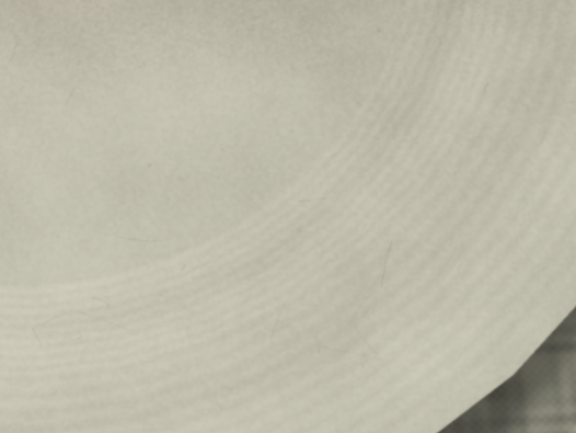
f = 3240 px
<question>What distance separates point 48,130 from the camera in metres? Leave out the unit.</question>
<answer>0.502</answer>
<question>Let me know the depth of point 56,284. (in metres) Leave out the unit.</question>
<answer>0.494</answer>
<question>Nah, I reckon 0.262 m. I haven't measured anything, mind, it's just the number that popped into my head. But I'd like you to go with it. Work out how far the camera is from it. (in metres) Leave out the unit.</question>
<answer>0.494</answer>
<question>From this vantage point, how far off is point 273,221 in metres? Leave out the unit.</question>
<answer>0.497</answer>
